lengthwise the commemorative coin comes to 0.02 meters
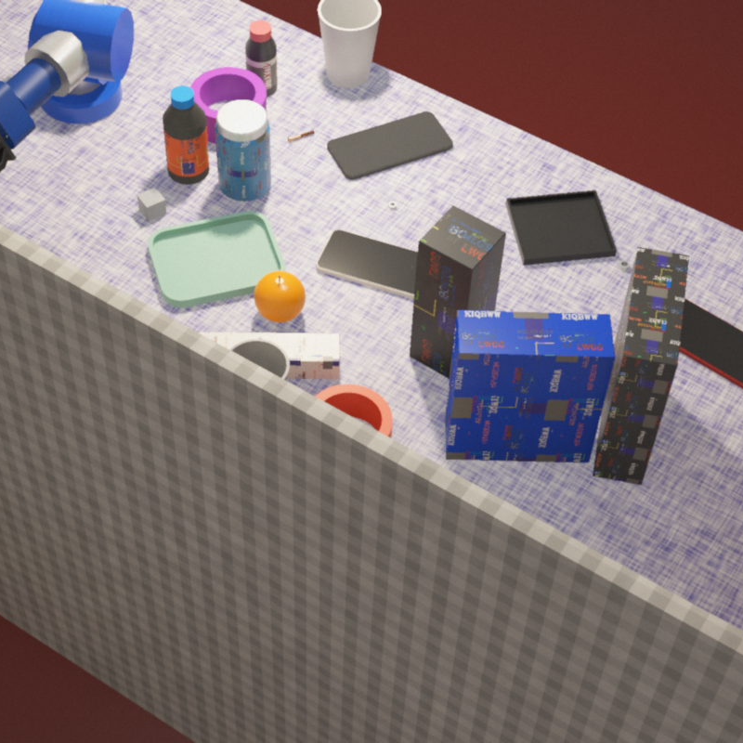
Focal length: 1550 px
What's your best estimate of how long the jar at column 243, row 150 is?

Roughly 0.13 meters.

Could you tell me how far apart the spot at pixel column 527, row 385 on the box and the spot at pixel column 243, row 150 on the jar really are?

Close to 0.52 meters.

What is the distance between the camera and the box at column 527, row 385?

The camera is 1.68 meters from the box at column 527, row 385.

